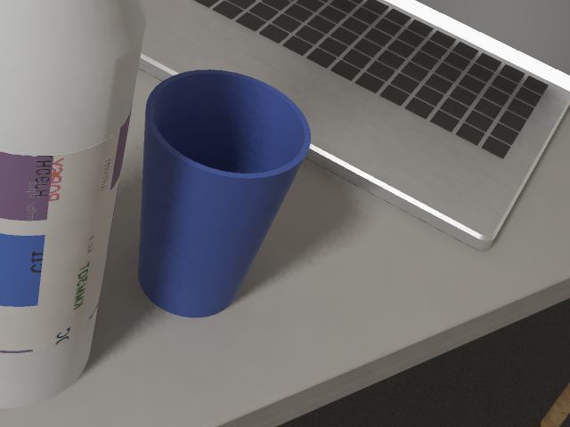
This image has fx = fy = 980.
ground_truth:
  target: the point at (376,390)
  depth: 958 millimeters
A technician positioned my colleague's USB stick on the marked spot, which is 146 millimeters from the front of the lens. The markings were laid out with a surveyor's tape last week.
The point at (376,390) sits 958 millimeters from the camera.
